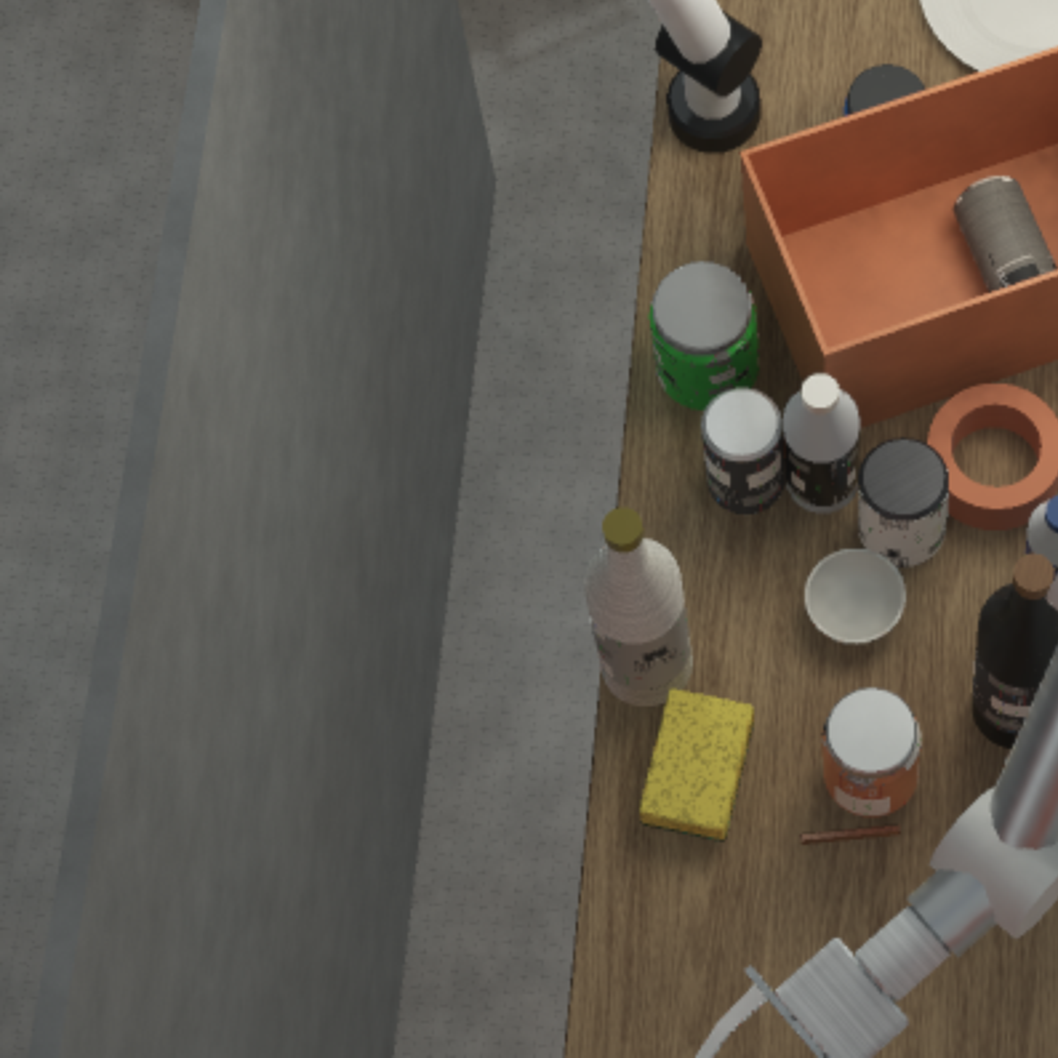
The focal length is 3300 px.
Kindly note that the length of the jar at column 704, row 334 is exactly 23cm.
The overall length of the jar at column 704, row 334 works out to 23cm.
